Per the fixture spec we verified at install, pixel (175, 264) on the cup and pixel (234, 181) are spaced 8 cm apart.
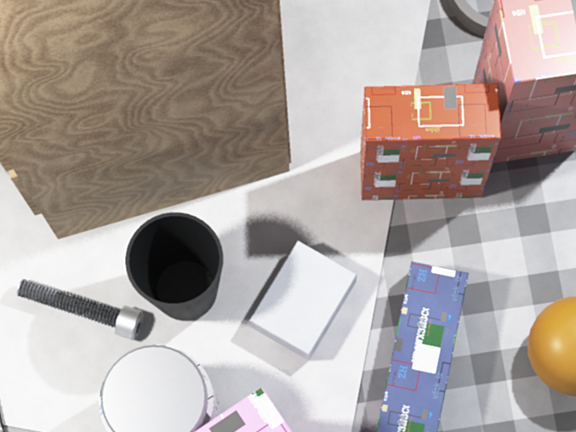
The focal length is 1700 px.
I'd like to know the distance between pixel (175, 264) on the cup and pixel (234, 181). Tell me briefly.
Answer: 8 cm, as you mentioned.
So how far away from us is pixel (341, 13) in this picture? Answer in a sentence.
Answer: The camera is 139 cm from pixel (341, 13).
